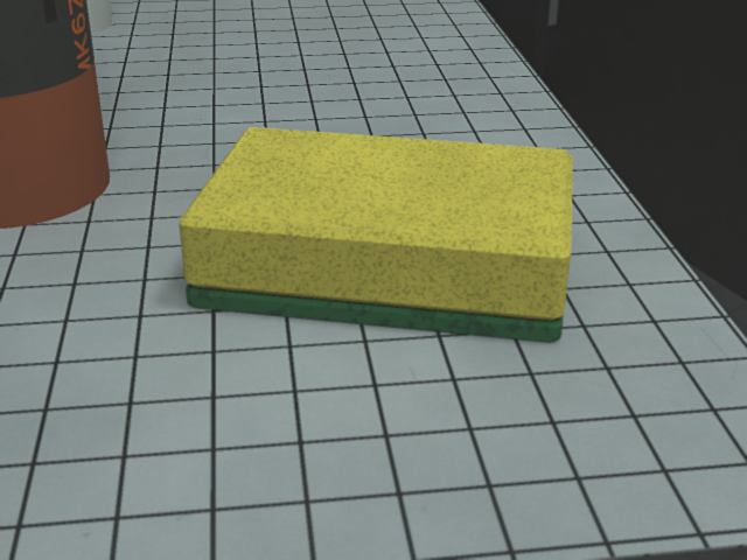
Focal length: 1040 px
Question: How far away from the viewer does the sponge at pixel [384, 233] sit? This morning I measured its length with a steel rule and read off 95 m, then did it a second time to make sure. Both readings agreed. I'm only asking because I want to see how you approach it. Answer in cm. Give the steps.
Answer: 95 m can't be right, so I'll go by the picture.
True size ≈ 9.5 cm
Endpoints: (180, 219), (570, 246)
Apparent size = √((570 − 180)² + (246 − 219)²) = 391 px
Depth = focal length × true size / apparent size = 1040 × 9.5 / 391 = 25.3 cm
